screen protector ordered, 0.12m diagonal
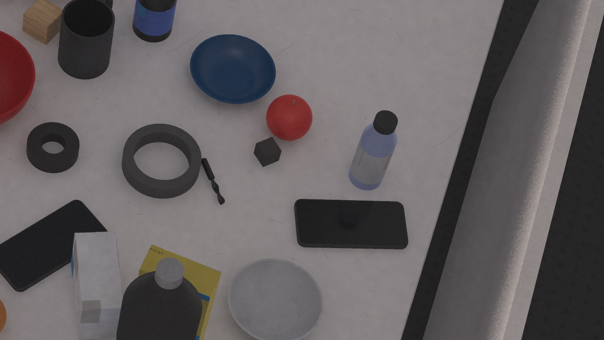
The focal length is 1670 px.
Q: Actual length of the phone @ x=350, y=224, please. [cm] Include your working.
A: Distance ≈ 219.5 cm
Edges: (295, 223), (406, 225)
Size in the image = √((406 - 295)² + (225 - 223)²) = 111 px
Physical size = distance × size in the image / focal length = 219.5 × 111 / 1670 = 14.6 cm
